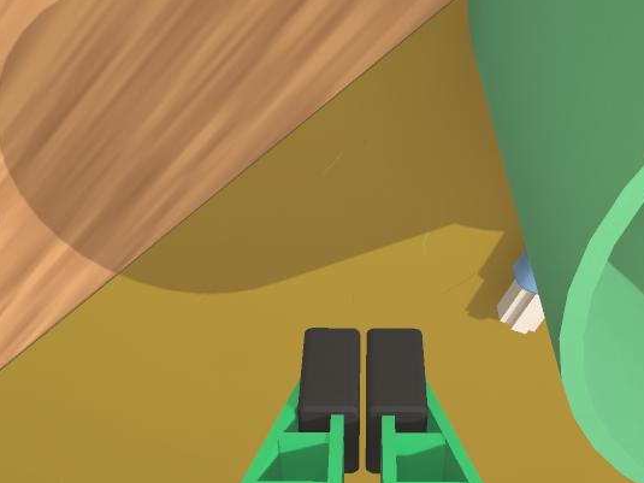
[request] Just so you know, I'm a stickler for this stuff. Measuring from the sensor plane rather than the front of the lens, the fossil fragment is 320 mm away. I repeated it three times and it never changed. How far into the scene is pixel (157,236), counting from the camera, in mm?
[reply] ~231 mm
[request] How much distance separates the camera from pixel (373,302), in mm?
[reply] ~242 mm
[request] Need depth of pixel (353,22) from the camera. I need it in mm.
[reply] ~189 mm
